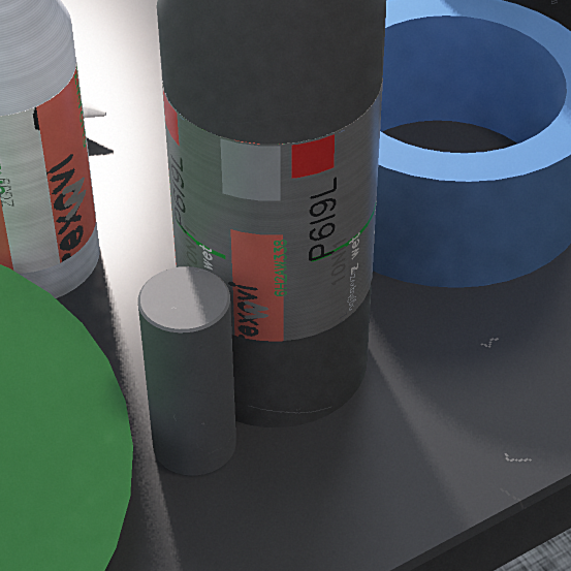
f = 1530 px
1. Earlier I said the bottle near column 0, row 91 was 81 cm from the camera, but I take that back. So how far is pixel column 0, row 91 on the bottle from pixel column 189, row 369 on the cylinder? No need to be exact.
About 10 cm apart.
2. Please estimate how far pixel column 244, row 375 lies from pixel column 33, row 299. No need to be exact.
Estimated: 8 cm.
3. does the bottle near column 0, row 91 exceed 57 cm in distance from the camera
no
